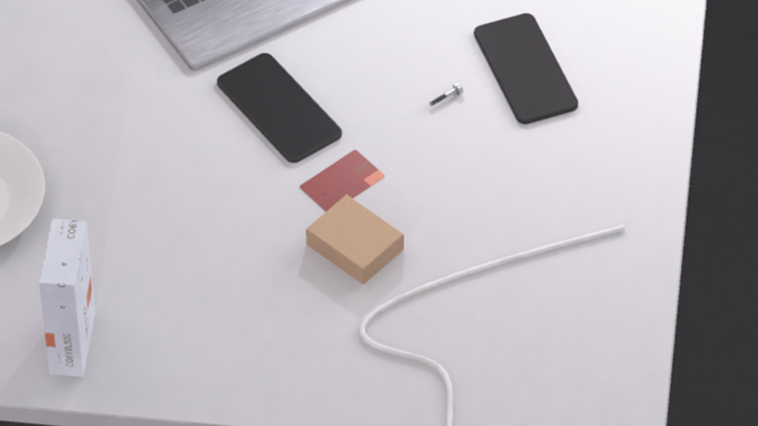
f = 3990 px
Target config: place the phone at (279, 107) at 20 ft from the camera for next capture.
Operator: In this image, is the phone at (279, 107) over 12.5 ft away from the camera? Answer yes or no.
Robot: yes
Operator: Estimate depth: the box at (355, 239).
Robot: 14.8 ft
